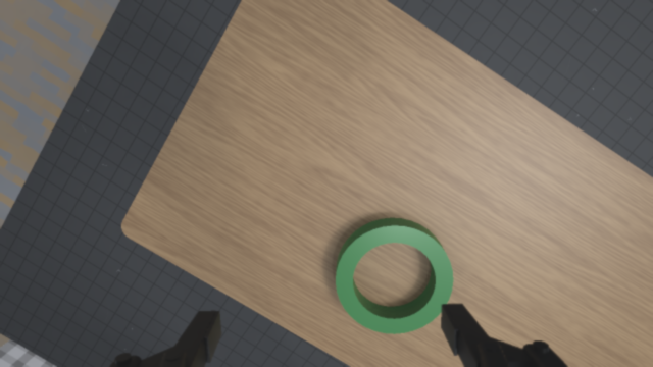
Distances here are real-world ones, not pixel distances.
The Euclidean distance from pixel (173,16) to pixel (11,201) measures 127 cm.
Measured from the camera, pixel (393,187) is 43 cm away.
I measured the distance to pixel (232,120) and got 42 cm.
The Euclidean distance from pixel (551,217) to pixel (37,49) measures 136 cm.
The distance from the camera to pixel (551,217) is 43 cm.
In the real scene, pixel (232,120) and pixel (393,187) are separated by 16 cm, point to point.
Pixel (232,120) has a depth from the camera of 42 cm.
